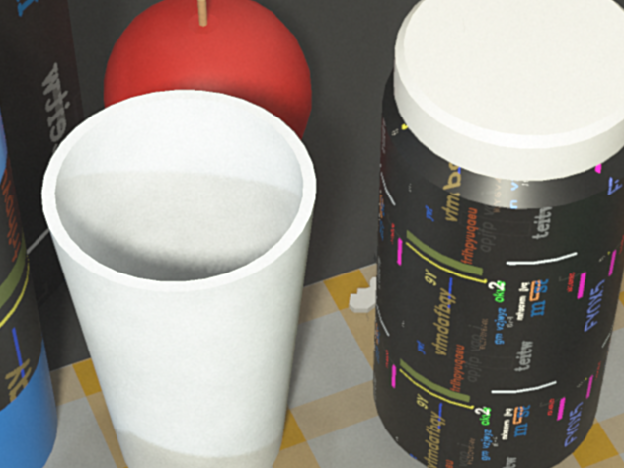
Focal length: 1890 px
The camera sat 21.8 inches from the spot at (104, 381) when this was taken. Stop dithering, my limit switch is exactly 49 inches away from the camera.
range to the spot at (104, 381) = 21.8 inches
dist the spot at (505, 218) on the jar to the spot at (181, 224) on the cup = 4.7 inches
